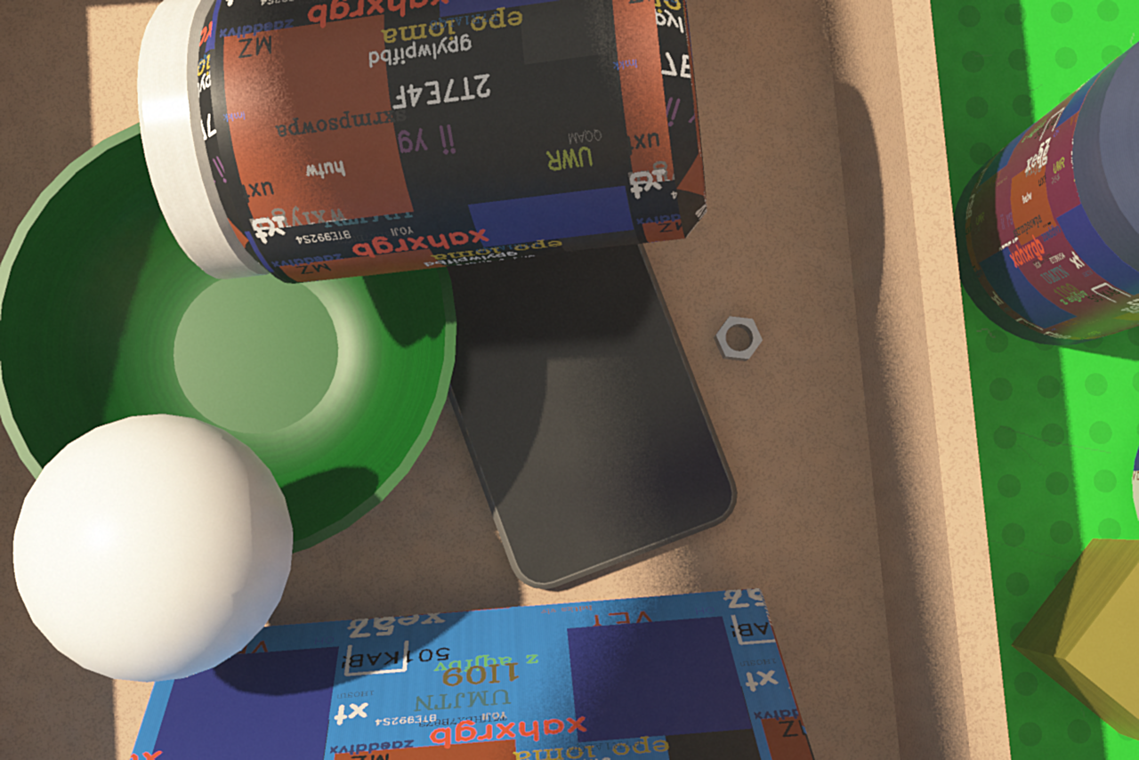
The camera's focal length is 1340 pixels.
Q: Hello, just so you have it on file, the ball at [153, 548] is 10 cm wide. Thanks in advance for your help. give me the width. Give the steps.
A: Physical span ≈ 10.0 cm (as stated)
No estimate is needed, so the answer is 10.0 cm.
